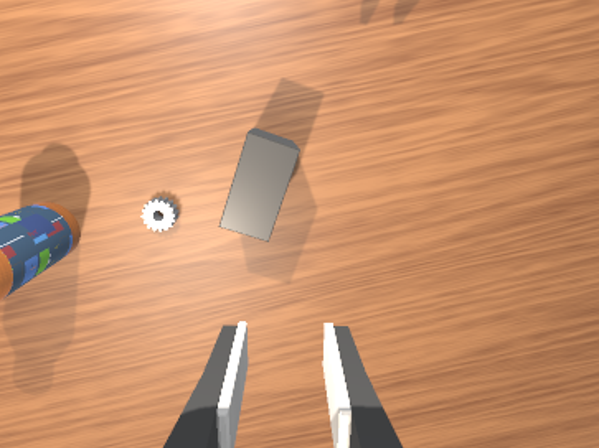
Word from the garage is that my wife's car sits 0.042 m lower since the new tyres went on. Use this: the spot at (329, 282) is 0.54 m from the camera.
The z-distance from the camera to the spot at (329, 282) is 0.54 m.
